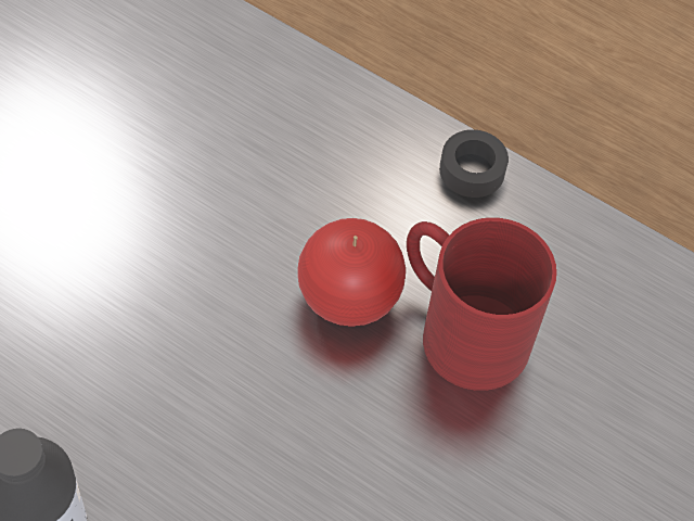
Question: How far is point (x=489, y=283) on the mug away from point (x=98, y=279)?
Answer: 289mm

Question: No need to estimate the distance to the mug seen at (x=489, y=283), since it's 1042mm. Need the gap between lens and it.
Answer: 1042mm

